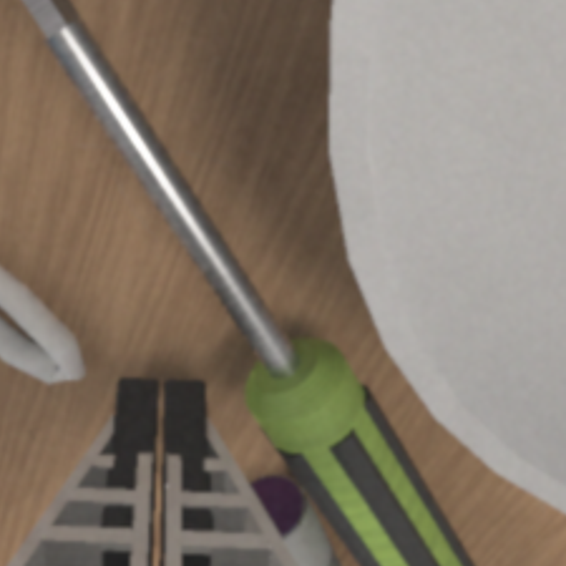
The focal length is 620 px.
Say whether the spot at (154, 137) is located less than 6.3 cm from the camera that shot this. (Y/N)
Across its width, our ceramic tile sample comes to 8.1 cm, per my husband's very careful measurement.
N

